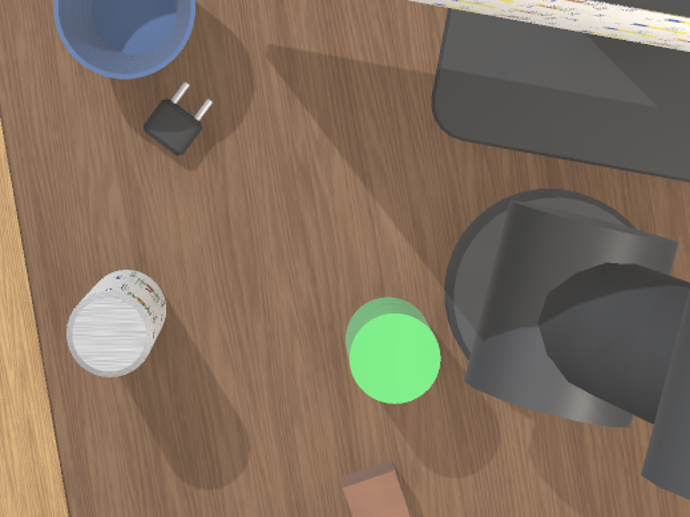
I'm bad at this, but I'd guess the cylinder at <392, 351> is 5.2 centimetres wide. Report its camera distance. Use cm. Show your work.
Physical span ≈ 5.6 cm
Edge pixels: (352, 370), (431, 330)
Span in pixels = √((431 − 352)² + (370 − 330)²) = 89 px
Focal length ≈ 1970 px
Distance from the camera = focal length × physical span ÷ span in pixels = 1970 × 5.6 ÷ 89 = 124.0 cm
